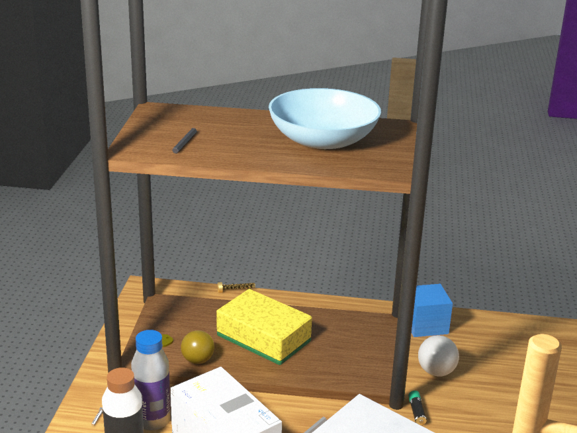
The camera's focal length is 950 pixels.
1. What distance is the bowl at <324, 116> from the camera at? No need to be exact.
That's 117 cm.
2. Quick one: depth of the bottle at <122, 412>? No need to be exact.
About 106 cm.
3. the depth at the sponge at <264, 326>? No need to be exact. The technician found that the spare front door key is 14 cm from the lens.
Approximately 123 cm.
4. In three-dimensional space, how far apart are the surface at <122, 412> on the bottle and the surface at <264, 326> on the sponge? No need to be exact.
Just about 24 cm.
